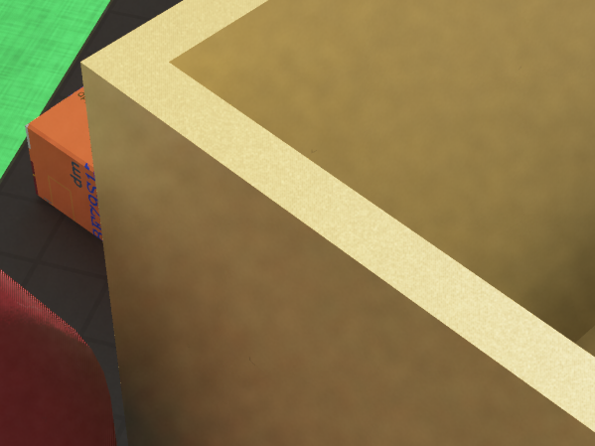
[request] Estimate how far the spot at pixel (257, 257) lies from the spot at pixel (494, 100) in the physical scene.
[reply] 99 millimeters
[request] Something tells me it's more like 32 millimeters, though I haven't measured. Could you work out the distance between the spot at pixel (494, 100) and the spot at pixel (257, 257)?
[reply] Estimated: 99 millimeters.
